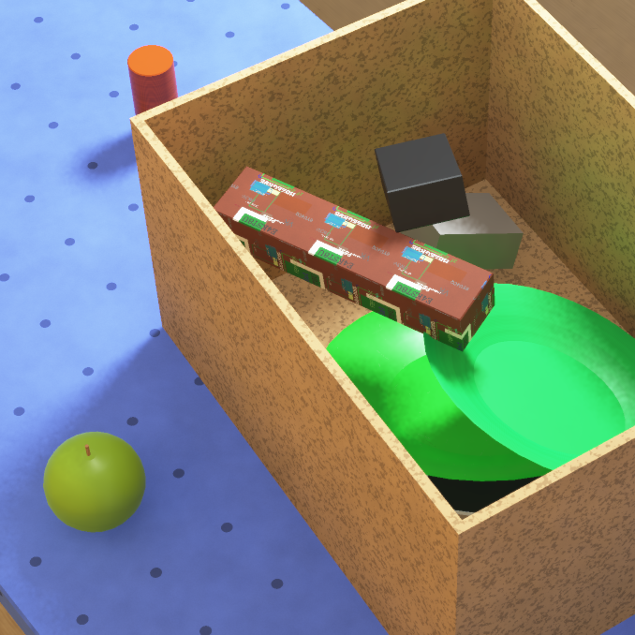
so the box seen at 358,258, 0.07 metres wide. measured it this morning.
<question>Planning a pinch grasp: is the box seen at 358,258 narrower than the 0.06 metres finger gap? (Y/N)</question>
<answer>N</answer>
